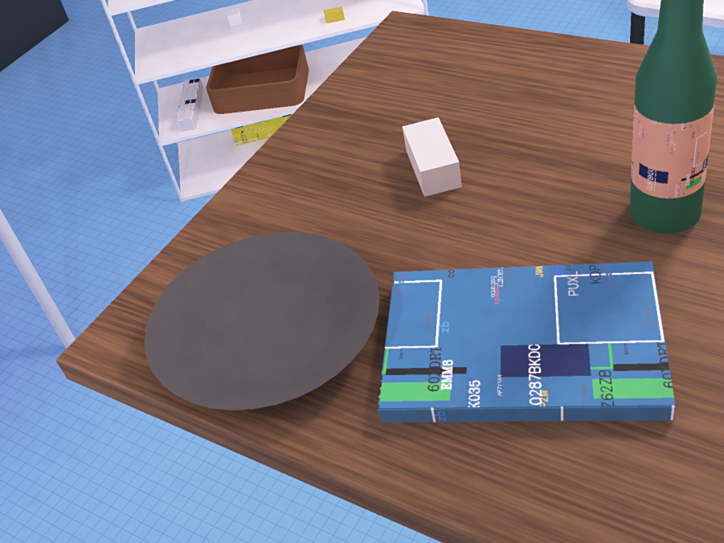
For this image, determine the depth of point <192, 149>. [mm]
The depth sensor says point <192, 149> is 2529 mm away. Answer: 2529 mm
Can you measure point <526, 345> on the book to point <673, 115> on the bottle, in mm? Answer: About 209 mm
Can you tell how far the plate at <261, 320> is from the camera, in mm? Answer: About 784 mm
